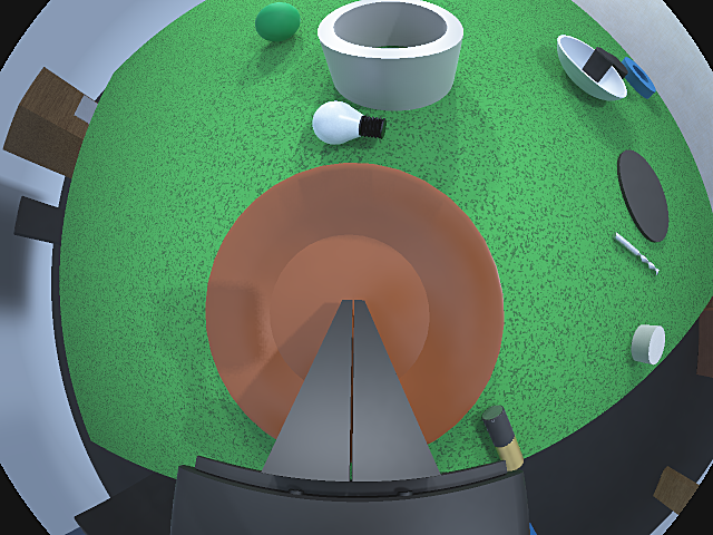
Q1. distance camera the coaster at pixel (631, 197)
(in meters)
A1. 0.113 m

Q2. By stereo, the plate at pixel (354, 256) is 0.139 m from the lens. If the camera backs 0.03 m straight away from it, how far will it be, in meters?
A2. 0.169 m

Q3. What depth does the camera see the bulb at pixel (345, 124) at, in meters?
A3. 0.13 m

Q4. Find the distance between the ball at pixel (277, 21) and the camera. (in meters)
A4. 0.146 m

